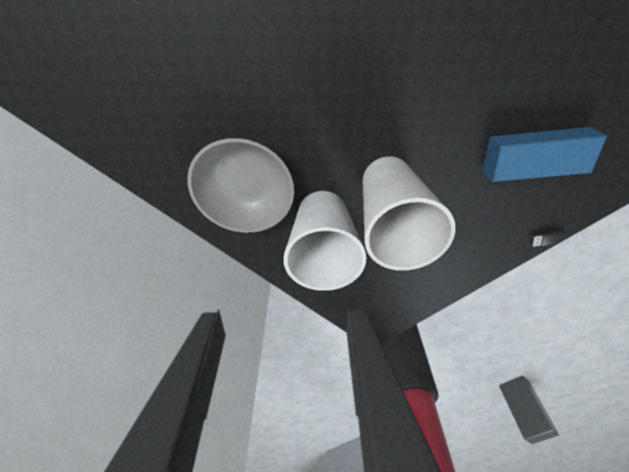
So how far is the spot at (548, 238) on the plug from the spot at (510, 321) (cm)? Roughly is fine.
126 centimetres
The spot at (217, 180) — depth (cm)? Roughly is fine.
34 centimetres
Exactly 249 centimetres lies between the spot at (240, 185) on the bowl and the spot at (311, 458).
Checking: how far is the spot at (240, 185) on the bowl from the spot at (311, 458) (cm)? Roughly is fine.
249 centimetres
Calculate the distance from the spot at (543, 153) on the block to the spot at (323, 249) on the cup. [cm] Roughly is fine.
22 centimetres
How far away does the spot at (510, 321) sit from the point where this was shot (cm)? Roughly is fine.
144 centimetres
